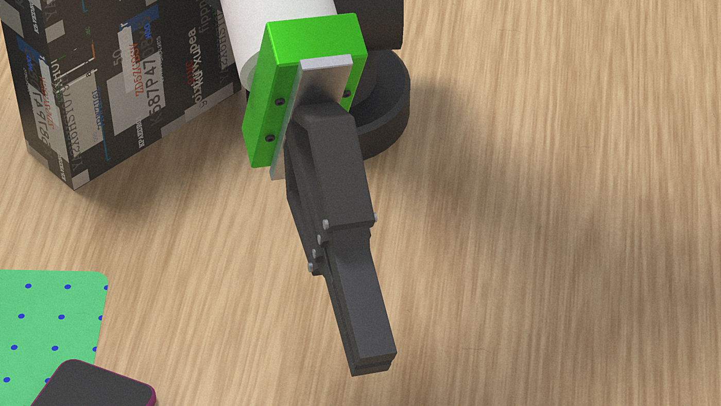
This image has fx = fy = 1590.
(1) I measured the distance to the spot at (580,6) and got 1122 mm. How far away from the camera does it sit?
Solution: 1122 mm
